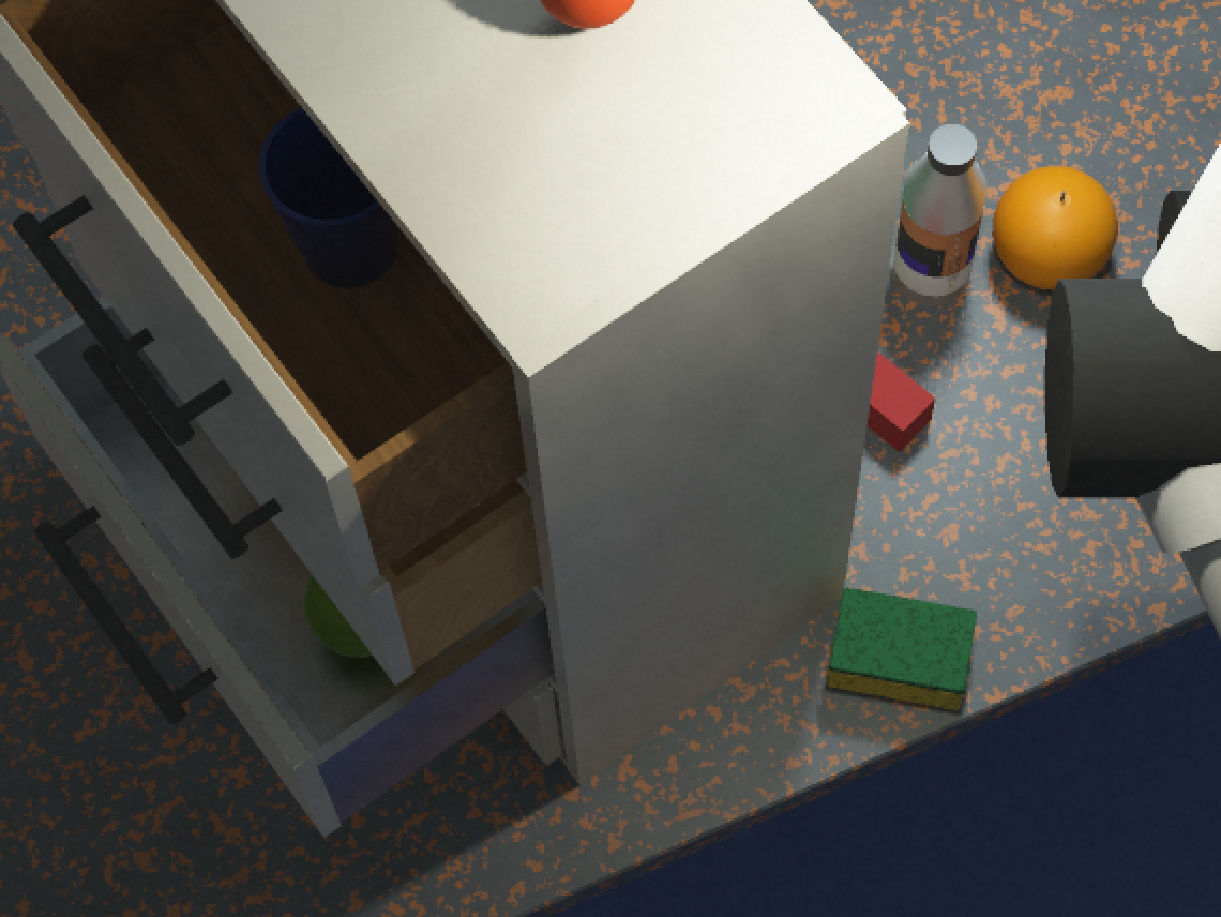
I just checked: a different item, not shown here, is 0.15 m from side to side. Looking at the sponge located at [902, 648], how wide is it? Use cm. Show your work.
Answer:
Distance from the camera ~ 171.4 cm
Edges: (893, 696), (910, 601)
Apparent size = sqrt((910 - 893)**2 + (696 - 601)**2) = 97 px
Focal length ~ 2720 px
Real size = distance from the camera * apparent size / focal length = 171.4 * 97 / 2720 = 6.1 cm
